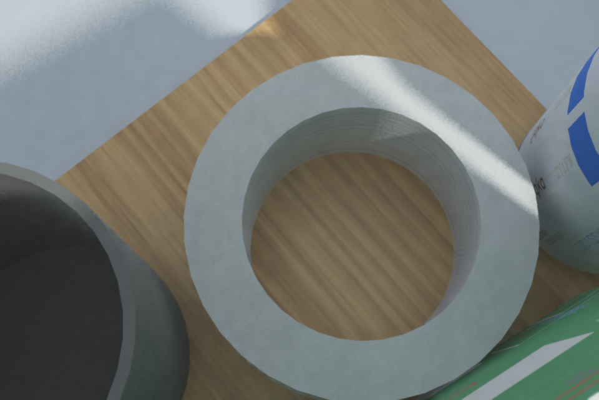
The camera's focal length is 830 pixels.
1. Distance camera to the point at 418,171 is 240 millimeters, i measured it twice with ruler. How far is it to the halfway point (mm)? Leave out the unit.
120
